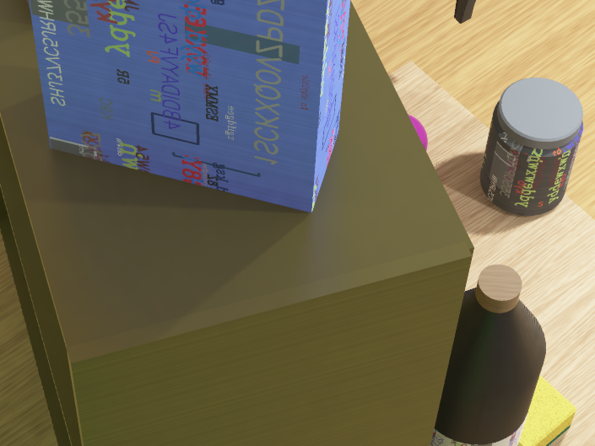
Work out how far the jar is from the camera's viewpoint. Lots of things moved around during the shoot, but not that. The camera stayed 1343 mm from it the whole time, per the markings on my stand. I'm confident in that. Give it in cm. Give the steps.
Distance ≈ 134.3 cm (given)
So the depth is 134.3 cm.
